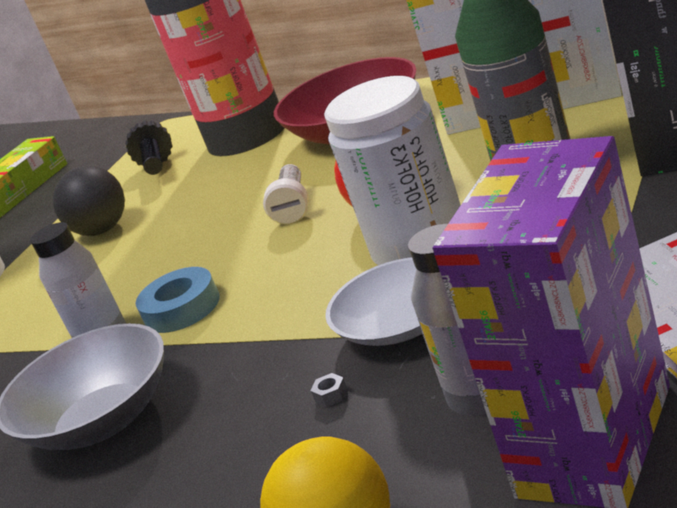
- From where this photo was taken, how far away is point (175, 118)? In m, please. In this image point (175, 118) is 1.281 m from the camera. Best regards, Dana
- 1.281 m
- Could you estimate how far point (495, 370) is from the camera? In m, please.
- 0.528 m
